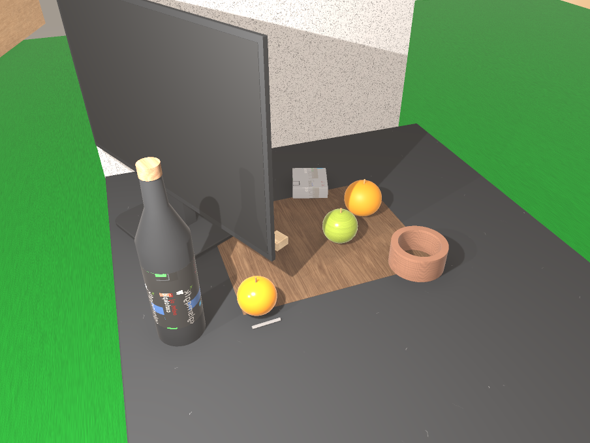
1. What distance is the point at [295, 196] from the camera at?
108.5 cm
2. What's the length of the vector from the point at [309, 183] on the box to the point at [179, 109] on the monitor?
37.5 cm
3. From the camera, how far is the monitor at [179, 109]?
79.4 cm
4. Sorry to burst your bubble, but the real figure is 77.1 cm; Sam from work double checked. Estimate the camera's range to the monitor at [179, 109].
77.1 cm
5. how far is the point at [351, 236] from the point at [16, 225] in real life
187.1 cm
